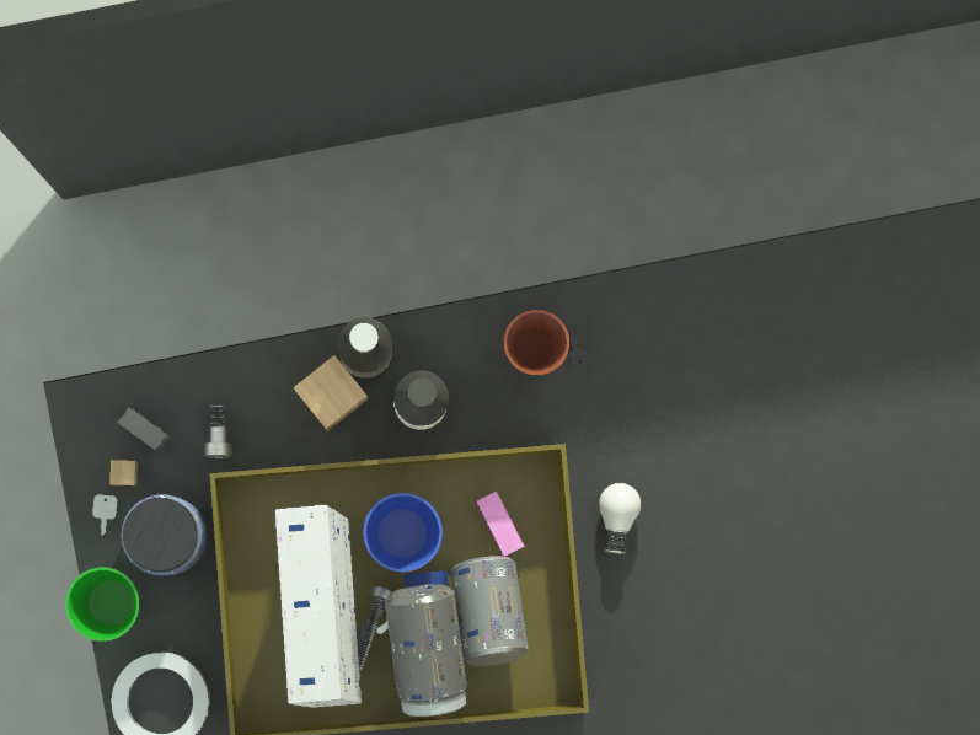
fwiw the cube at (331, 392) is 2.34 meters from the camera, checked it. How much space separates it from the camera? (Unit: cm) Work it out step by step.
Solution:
Distance: about 234.0 cm (from the question)
So the depth is 234.0 cm.
